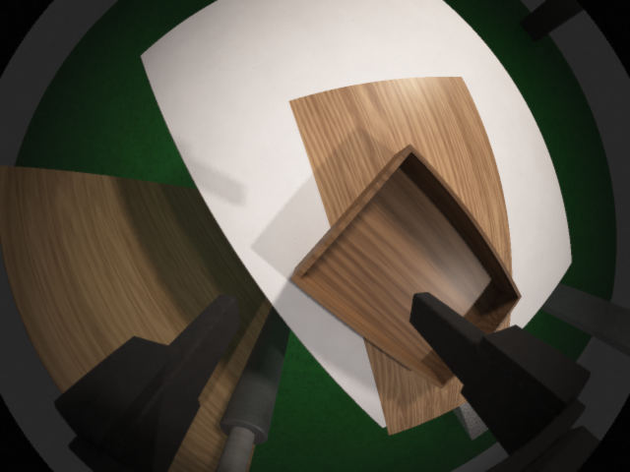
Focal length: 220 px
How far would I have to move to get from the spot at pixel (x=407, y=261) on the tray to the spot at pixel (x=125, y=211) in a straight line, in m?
0.685
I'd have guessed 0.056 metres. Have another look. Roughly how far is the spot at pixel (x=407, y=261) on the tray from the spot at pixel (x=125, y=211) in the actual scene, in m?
0.685
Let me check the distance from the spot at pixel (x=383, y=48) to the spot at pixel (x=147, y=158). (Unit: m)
1.491
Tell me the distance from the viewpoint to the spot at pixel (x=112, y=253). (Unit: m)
0.357
